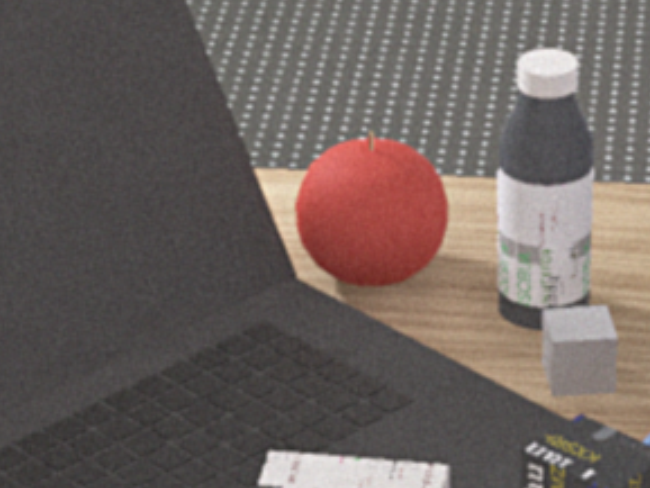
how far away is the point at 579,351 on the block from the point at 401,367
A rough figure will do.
0.1 m
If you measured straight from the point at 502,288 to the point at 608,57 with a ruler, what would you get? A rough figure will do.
1.8 m
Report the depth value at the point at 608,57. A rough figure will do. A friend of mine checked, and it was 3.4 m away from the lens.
3.4 m
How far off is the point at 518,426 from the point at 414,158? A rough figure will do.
0.2 m
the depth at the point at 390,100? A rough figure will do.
3.3 m
